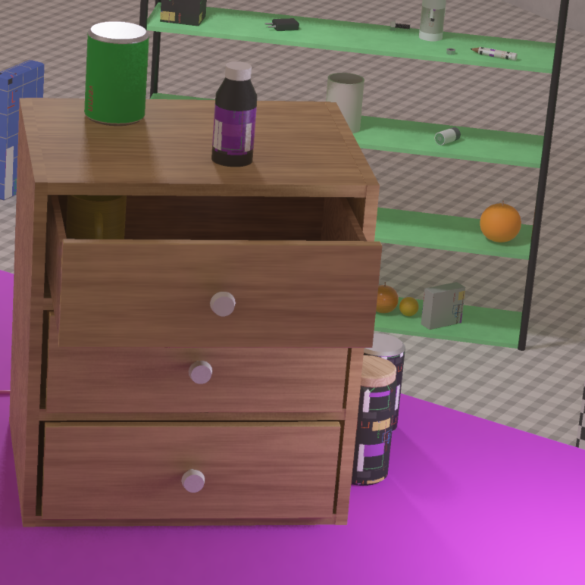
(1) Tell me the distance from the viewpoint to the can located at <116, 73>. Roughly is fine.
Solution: About 10 feet
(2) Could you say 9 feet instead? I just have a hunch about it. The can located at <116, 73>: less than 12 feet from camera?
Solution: Yep
